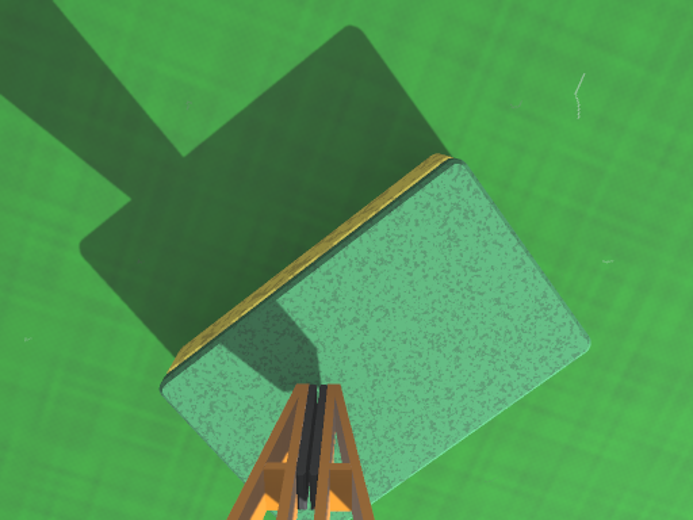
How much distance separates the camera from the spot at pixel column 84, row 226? 159 mm
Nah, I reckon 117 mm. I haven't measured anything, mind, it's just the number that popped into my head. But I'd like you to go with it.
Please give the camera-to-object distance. 159 mm
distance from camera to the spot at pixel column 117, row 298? 164 mm
